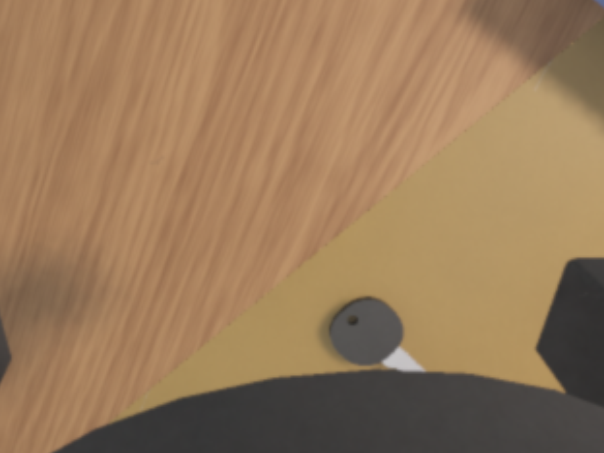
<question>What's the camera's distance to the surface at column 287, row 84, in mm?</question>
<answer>184</answer>
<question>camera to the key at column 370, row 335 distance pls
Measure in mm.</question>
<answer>205</answer>
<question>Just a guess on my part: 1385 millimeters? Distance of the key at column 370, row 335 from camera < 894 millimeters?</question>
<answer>yes</answer>
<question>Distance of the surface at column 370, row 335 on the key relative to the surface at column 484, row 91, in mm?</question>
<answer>90</answer>
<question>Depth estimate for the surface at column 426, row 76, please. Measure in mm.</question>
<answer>187</answer>
